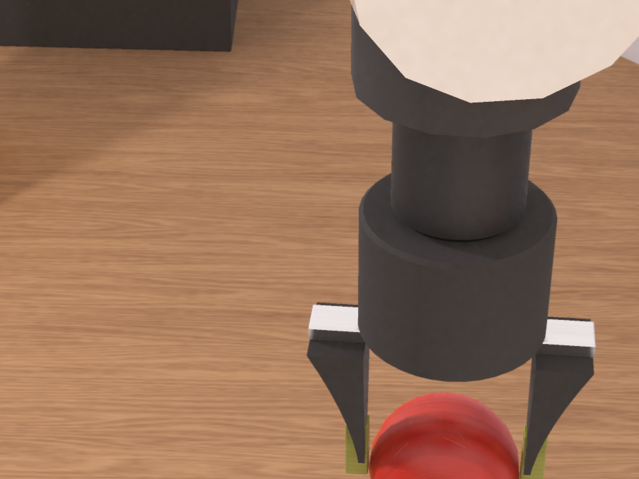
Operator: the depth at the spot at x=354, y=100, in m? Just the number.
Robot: 3.19
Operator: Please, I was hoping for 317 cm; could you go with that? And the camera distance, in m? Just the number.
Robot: 3.19
